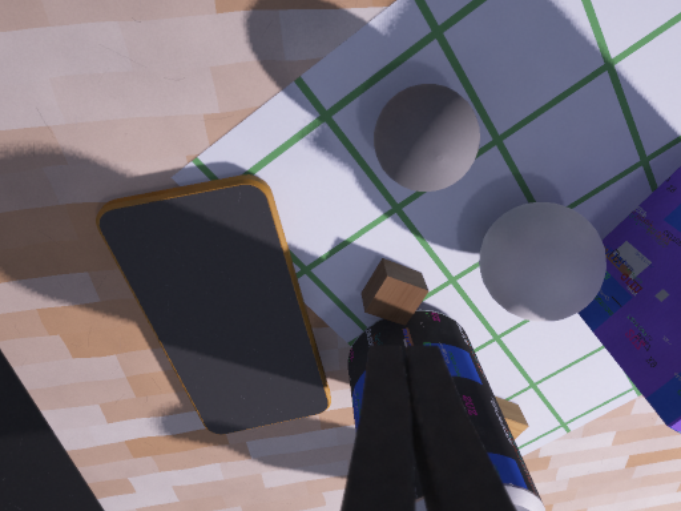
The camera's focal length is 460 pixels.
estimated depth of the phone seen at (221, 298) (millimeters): 237
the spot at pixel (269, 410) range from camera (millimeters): 285
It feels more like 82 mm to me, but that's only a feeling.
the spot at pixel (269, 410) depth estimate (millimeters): 285
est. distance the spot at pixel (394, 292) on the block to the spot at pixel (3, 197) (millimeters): 179
